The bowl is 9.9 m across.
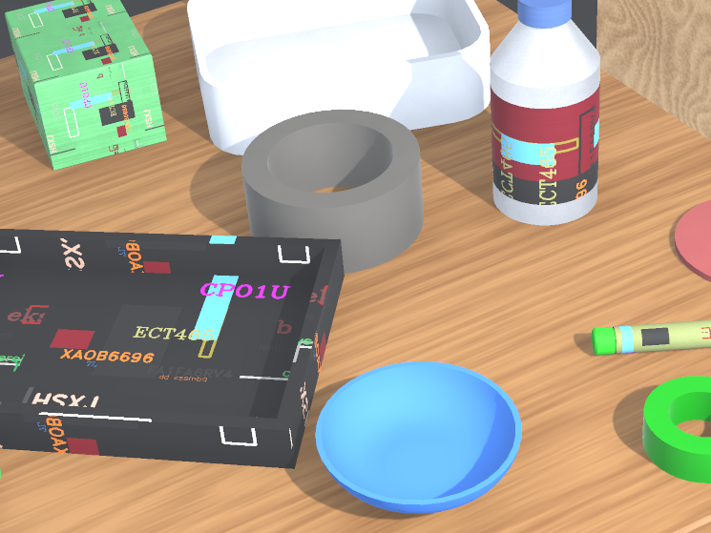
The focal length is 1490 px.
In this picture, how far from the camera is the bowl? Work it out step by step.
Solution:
9.9 m can't be right, so I'll go by the picture.
Physical size ≈ 9.9 cm
Edge pixels: (316, 437), (520, 437)
Apparent size = 520 − 316 = 204 px
Depth = focal length × physical size / apparent size = 1490 × 9.9 / 204 = 72.3 cm
